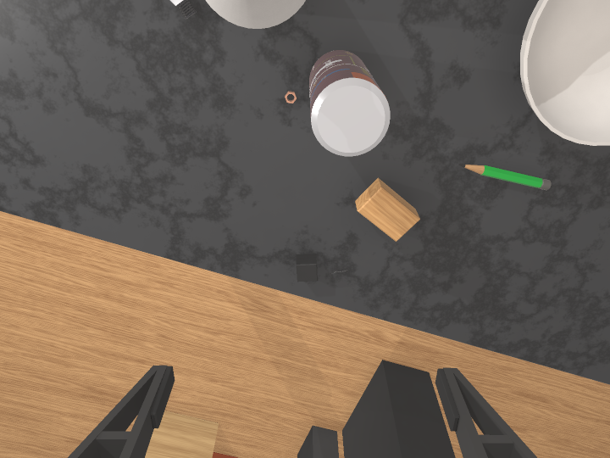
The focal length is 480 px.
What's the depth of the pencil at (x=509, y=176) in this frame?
~468 millimetres
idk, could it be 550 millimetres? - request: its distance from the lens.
~468 millimetres
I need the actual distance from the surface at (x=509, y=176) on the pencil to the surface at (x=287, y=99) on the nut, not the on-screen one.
~229 millimetres
